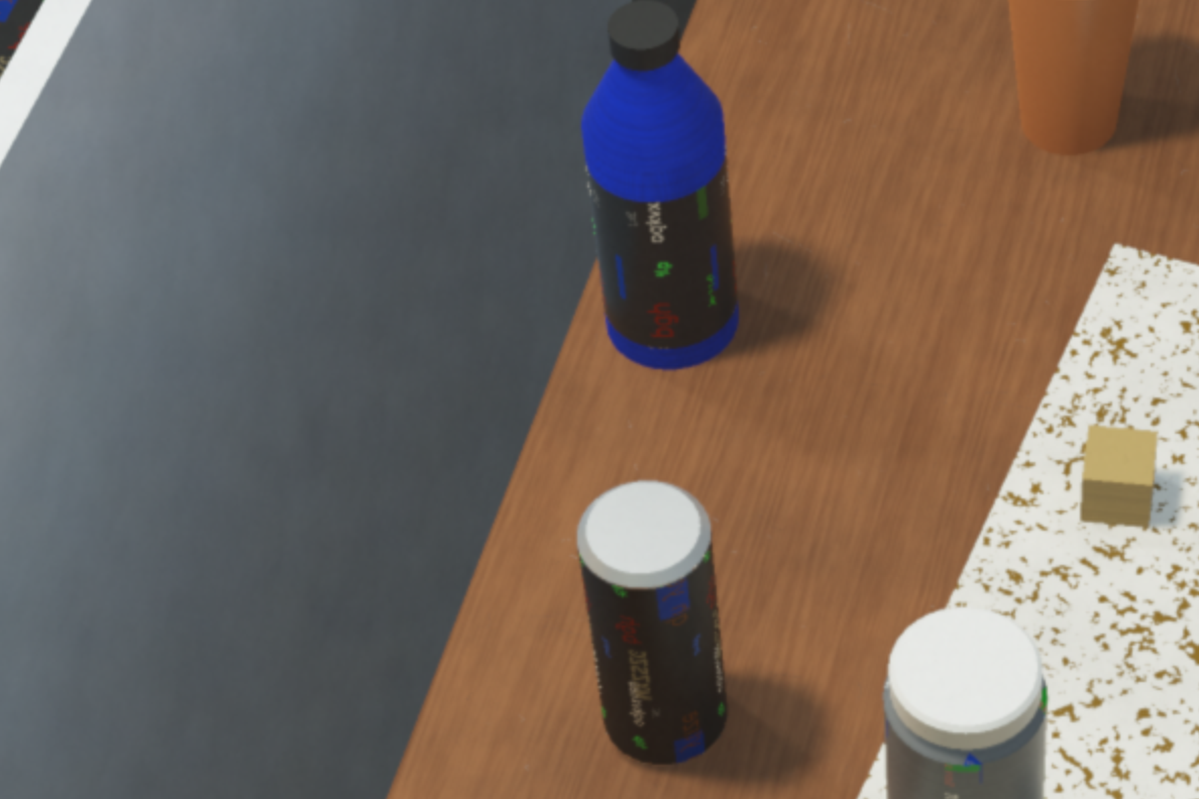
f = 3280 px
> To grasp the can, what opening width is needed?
Around 5 cm.
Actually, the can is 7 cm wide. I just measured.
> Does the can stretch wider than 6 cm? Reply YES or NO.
YES.
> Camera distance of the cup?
Around 208 cm.
